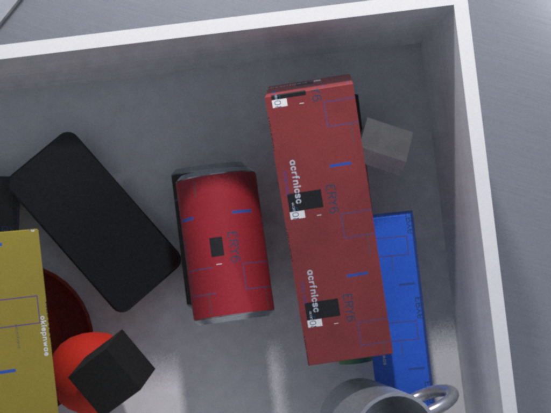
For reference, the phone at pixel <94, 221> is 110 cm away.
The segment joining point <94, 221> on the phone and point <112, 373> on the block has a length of 16.2 cm.
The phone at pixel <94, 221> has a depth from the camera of 110 cm.
